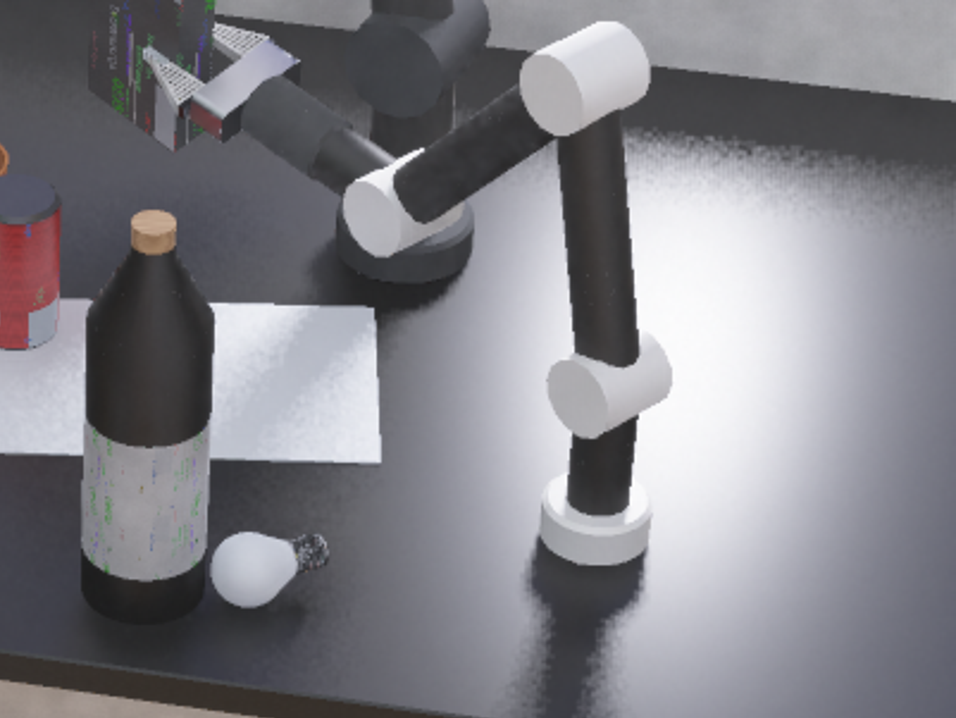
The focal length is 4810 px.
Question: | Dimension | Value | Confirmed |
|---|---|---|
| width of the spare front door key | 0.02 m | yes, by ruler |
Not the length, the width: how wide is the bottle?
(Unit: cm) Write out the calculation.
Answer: Distance ≈ 330.5 cm
Edges: (84, 415), (210, 419)
Size in pixels = √((210 − 84)² + (419 − 415)²) = 126 px
Actual size = distance × size in pixels / focal length = 330.5 × 126 / 4810 = 8.7 cm
